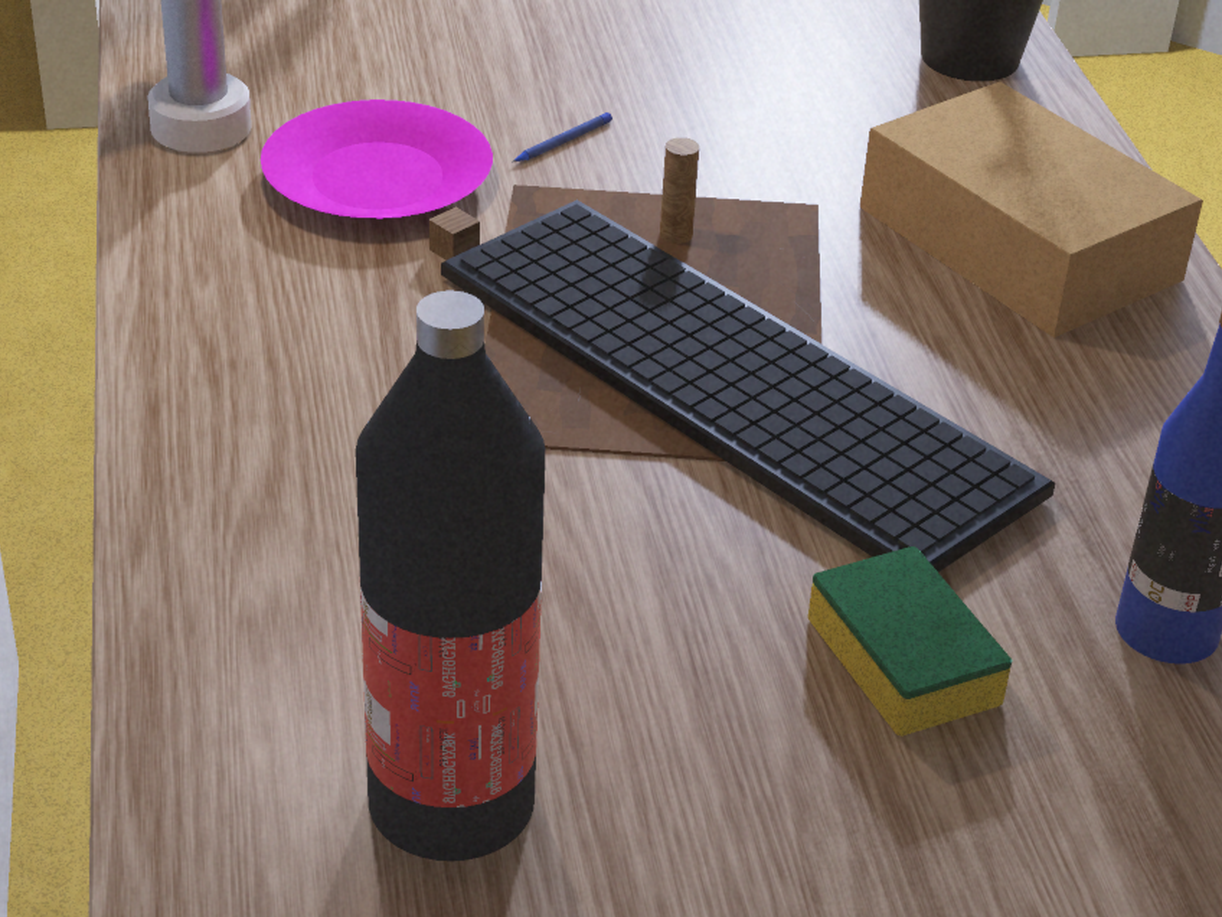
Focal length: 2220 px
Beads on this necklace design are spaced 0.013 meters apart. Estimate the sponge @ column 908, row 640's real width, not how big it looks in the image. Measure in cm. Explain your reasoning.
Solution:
Depth ≈ 124.3 cm
Opposite edges: (854, 680), (960, 599)
Apparent size = √((960 − 854)² + (680 − 599)²) = 133 px
True size = depth × apparent size ÷ focal length = 124.3 × 133 ÷ 2220 = 7.4 cm
